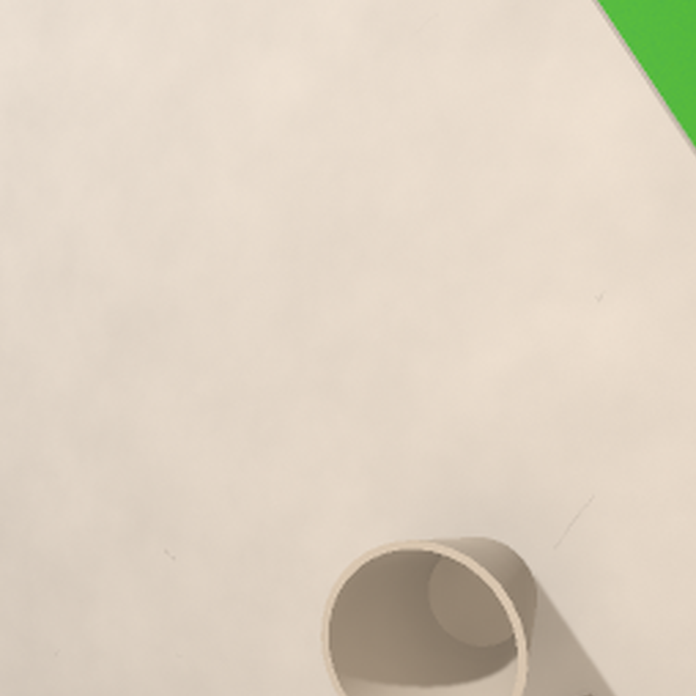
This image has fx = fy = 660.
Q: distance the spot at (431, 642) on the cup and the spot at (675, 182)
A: approximately 8.4 inches
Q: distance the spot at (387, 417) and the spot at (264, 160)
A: approximately 5.6 inches
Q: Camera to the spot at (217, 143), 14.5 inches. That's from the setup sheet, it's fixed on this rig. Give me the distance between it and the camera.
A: 14.5 inches
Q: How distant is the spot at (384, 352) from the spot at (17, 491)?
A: approximately 10.2 inches
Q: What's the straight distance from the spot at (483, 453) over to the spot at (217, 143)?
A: approximately 8.2 inches
